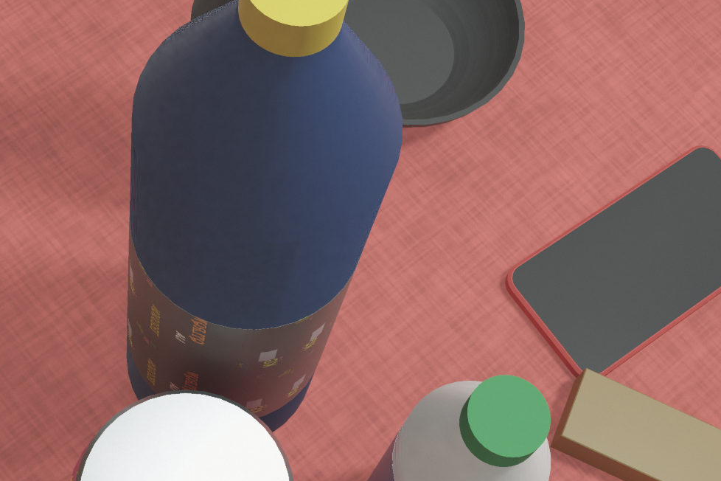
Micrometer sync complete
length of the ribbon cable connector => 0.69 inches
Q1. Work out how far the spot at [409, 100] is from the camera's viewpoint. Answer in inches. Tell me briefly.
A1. It's about 28.8 inches away.

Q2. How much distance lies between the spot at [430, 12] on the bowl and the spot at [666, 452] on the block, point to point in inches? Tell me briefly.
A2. Estimated: 10.4 inches.

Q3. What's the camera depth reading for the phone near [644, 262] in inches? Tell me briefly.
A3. Roughly 28 inches from the viewpoint.

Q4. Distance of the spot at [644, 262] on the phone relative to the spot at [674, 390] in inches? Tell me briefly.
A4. Estimated: 2.6 inches.

